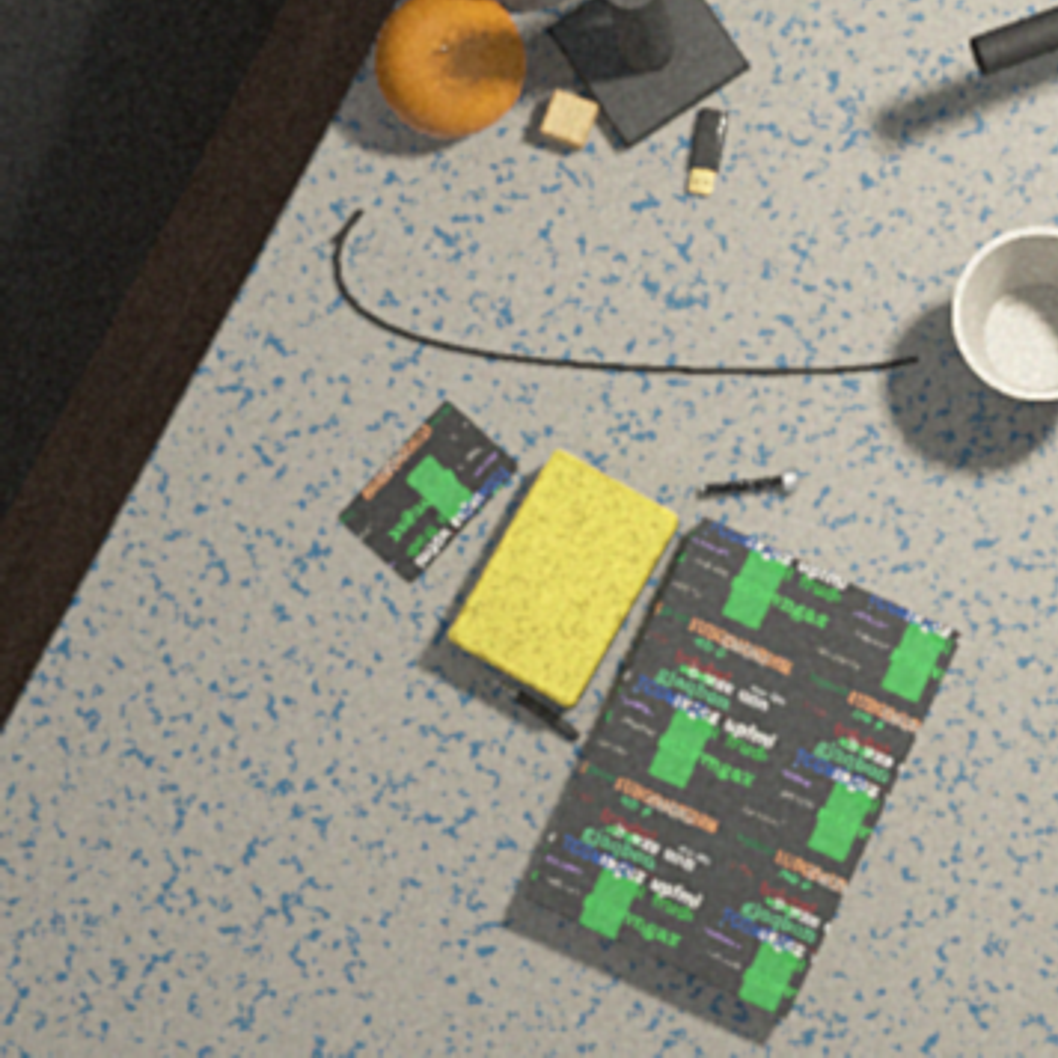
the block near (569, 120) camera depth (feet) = 12.6
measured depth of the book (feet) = 12.5
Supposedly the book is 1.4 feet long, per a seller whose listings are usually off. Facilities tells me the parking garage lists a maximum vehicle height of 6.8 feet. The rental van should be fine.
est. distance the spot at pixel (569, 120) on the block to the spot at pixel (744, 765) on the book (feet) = 1.2
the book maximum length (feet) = 0.7
